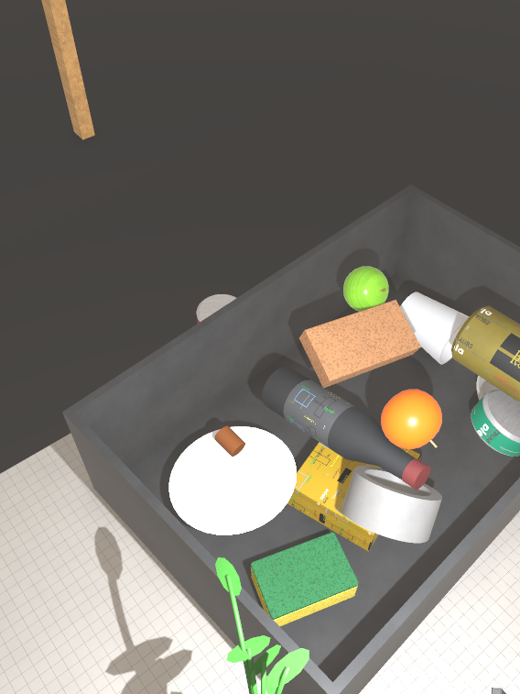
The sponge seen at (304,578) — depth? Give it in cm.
72.5 cm
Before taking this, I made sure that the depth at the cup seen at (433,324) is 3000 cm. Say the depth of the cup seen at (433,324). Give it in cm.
About 93.7 cm, going by the photo. Is 3000 cm a typo?
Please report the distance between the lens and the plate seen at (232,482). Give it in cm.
81.7 cm
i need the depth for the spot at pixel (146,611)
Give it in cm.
74.4 cm
